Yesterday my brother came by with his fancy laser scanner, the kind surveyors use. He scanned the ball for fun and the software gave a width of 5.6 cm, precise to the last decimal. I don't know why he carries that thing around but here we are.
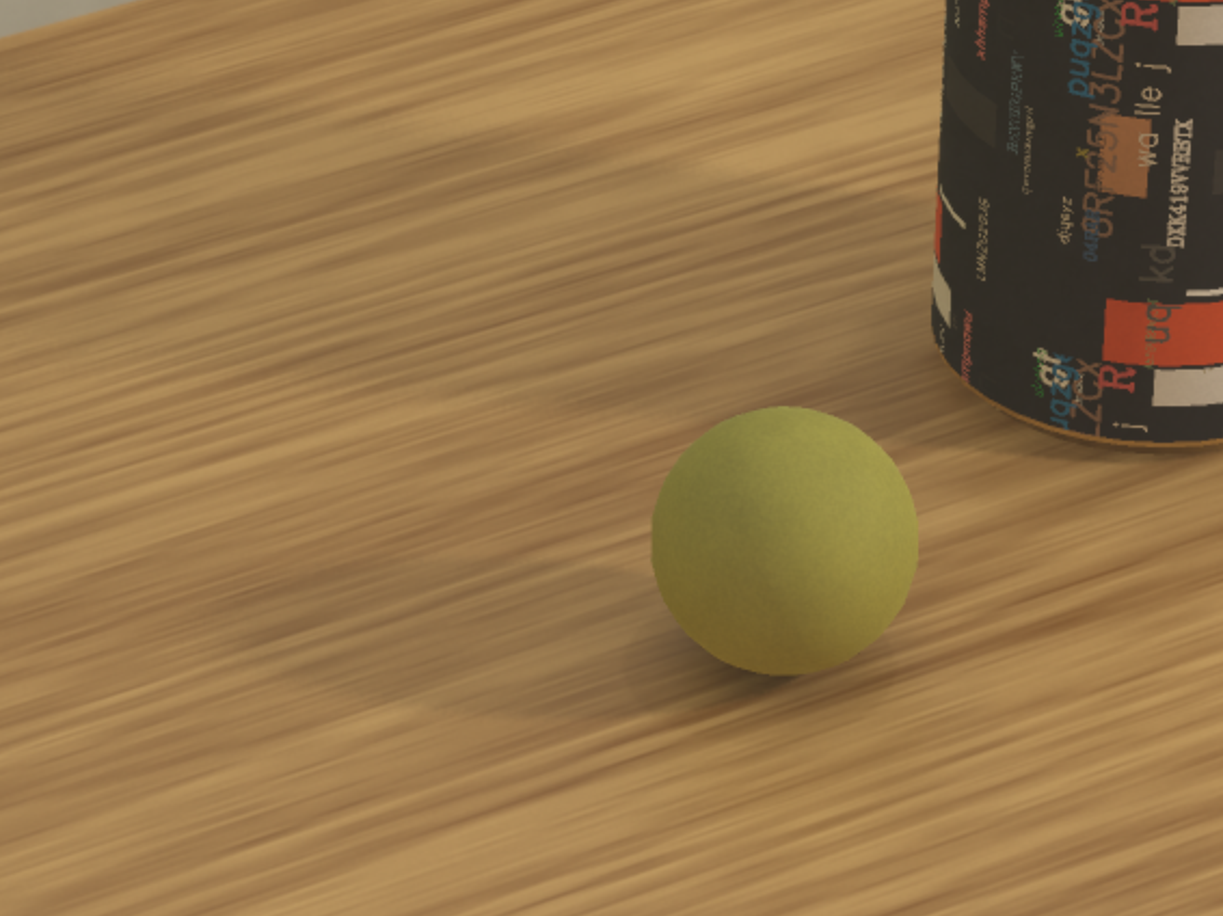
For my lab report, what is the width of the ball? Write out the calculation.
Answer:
Real span ≈ 5.6 cm, as given
So the width is 5.6 cm.
